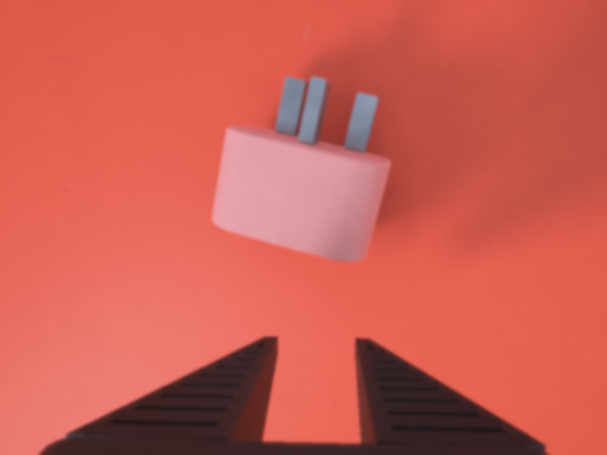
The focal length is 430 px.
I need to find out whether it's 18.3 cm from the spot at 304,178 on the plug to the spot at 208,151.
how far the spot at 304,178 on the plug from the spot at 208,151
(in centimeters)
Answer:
5.3
